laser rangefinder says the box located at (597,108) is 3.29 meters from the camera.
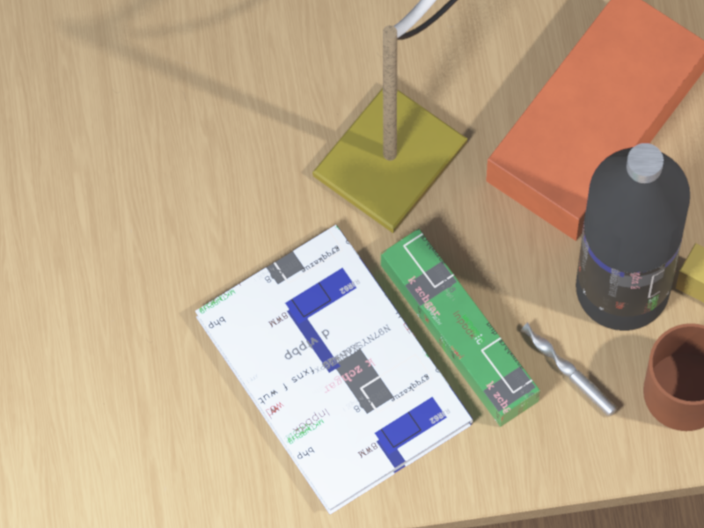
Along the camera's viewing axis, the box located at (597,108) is 3.29 meters out.
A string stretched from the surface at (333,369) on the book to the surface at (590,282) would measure 0.25 meters.
